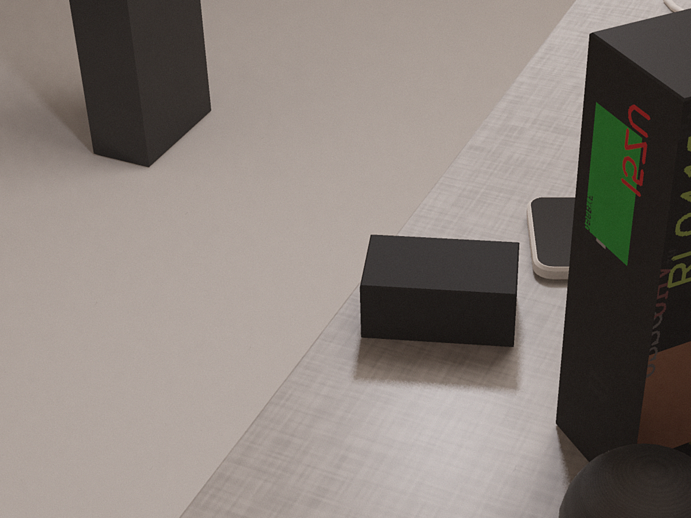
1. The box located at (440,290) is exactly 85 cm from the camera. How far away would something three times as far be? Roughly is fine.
That would be 255 cm.
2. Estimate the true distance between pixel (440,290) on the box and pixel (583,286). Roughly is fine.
Straight line: 14 cm.
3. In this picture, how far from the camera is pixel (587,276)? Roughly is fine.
Depth: 72 cm.
